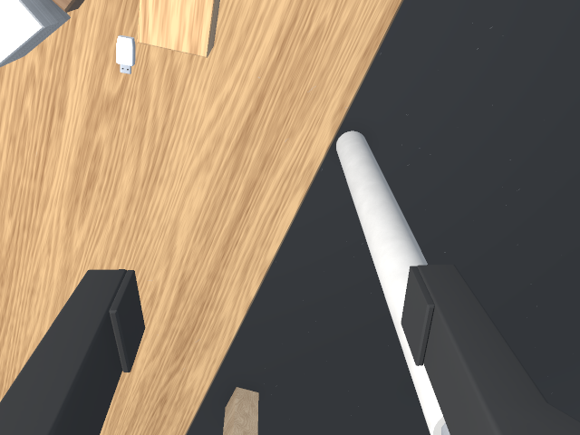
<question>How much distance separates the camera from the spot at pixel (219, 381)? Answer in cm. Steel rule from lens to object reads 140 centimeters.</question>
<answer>140 centimeters</answer>
